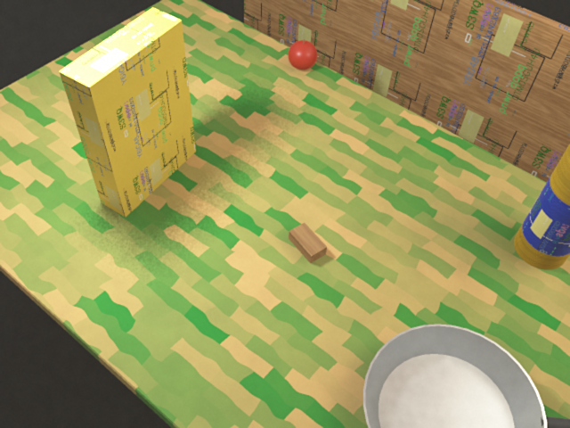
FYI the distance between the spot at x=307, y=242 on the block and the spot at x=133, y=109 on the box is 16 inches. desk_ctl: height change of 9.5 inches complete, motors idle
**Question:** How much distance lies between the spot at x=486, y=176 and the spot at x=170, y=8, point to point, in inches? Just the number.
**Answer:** 38.5

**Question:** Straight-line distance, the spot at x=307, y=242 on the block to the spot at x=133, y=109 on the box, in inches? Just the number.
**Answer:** 16

